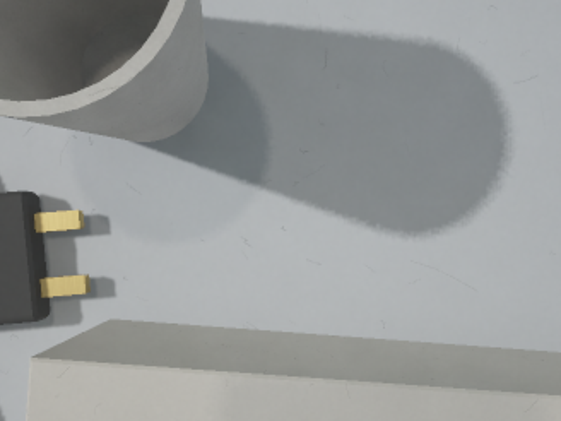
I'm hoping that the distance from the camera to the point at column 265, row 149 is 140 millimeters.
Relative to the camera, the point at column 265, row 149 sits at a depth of 217 millimeters.
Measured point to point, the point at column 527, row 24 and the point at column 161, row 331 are 166 millimeters apart.
